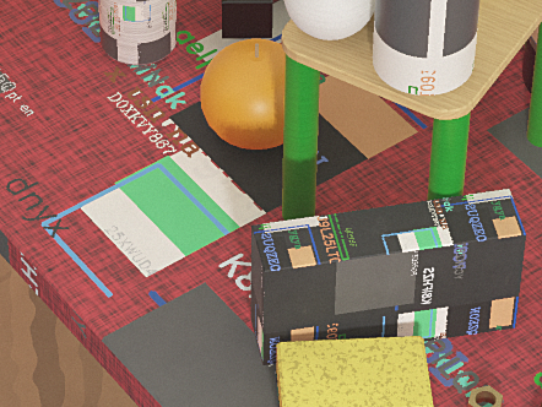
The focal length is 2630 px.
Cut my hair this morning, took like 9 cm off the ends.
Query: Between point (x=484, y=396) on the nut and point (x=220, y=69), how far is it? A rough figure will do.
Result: 29 cm
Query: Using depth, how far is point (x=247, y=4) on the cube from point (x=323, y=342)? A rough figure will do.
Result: 31 cm
